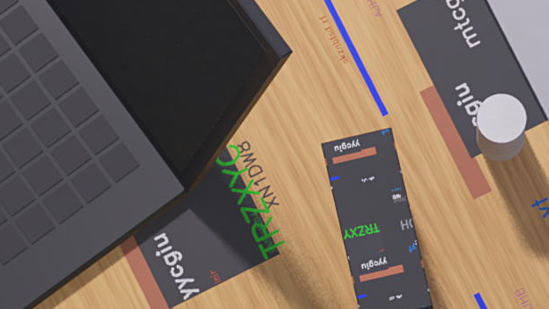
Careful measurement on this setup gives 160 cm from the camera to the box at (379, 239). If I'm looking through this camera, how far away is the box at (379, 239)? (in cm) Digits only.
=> 160
